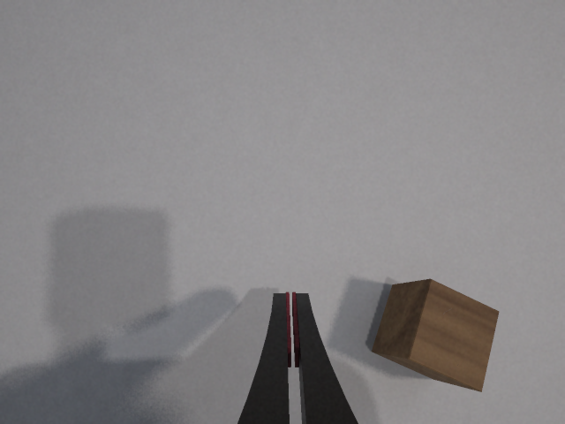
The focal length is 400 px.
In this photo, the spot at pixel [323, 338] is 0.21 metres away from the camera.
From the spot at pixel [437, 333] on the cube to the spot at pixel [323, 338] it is 0.06 metres.
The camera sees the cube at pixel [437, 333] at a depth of 0.18 metres.
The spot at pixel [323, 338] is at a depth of 0.21 metres.
